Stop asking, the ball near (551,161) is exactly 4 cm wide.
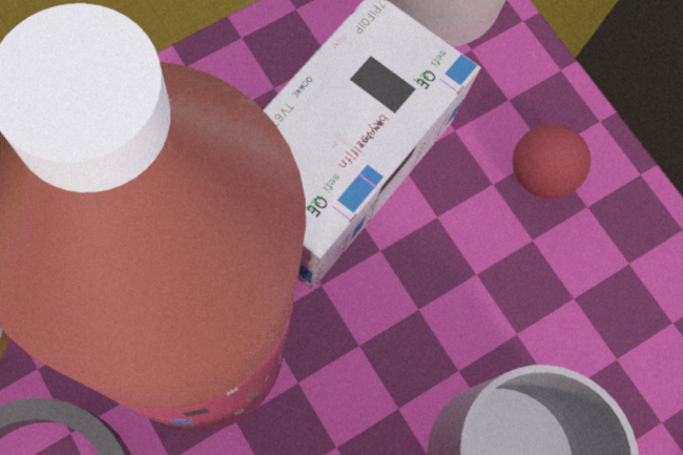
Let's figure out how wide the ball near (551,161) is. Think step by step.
Real size: about 4.0 cm (your figure)
Answer: 4.0 cm
